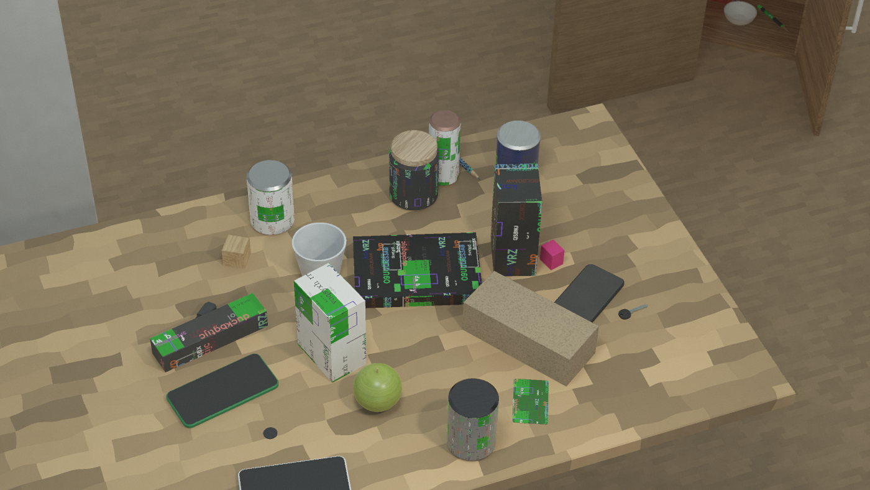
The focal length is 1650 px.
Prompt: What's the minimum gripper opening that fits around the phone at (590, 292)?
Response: 0.07 m

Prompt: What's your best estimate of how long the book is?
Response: 0.2 m

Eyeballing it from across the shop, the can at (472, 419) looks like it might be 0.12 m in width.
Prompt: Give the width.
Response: 0.07 m

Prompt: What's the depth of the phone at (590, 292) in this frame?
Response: 2.68 m

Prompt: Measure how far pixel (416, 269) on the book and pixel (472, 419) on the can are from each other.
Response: 0.39 m

